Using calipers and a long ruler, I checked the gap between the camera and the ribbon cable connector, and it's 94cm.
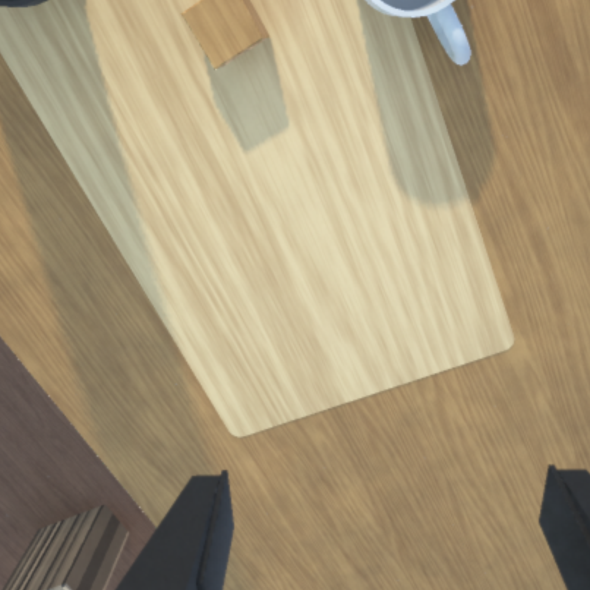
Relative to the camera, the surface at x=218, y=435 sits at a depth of 56.1cm.
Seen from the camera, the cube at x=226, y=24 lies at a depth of 37.5cm.
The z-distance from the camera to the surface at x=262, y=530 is 60.9cm.
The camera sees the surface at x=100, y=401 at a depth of 55.4cm.
